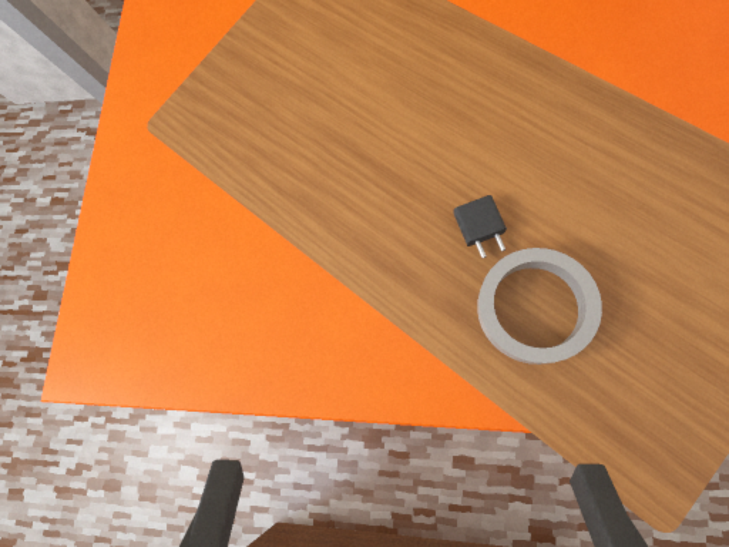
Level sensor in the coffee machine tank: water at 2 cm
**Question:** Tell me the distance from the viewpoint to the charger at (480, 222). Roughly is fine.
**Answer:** 42 cm.

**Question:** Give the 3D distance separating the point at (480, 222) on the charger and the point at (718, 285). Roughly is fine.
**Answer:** 21 cm.

